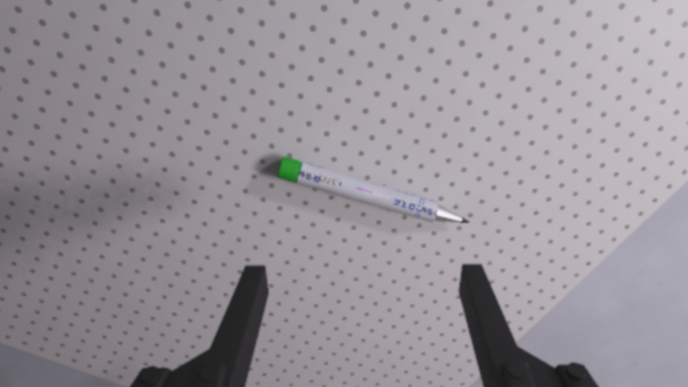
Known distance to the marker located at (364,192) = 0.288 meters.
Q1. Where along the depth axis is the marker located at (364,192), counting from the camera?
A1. 0.288 meters

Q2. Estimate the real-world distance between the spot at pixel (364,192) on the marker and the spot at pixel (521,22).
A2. about 0.131 meters

